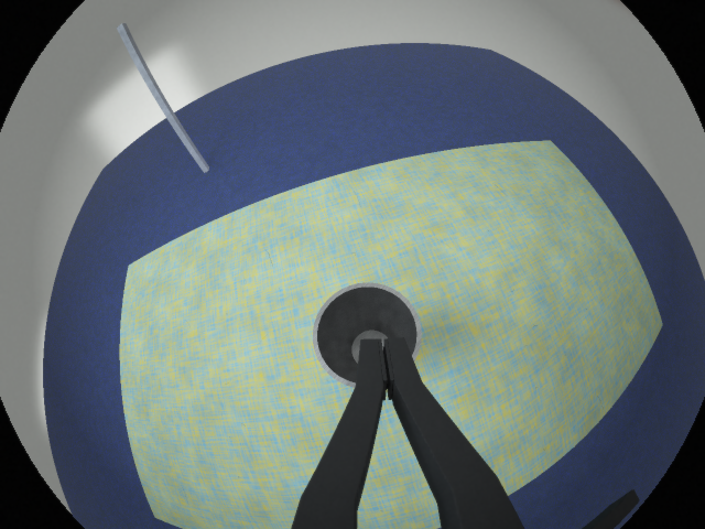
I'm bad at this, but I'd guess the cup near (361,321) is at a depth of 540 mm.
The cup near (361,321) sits 209 mm from the camera.
